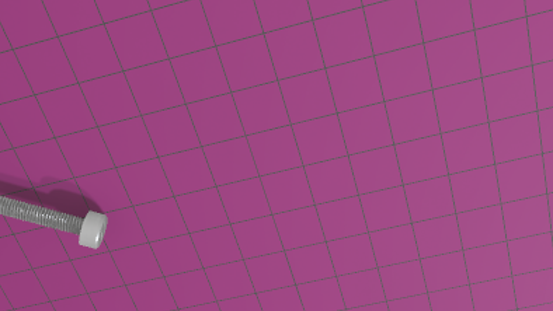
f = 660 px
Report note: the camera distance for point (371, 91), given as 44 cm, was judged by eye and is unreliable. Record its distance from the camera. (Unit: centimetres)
19.7 cm

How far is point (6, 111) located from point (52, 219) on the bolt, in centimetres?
3.6 cm

